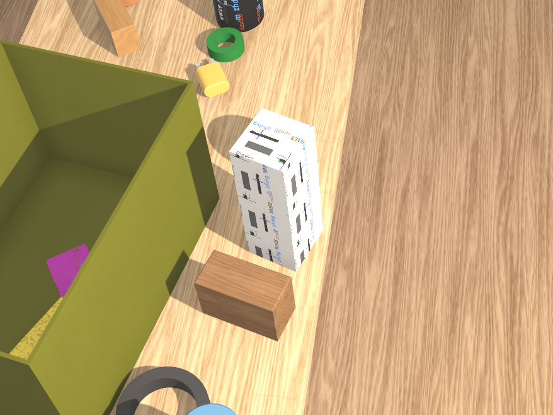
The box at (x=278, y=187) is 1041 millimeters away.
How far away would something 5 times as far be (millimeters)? That would be 5205 millimeters.
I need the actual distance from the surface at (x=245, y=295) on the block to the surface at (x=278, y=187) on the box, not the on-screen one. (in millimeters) Straight line: 131 millimeters.
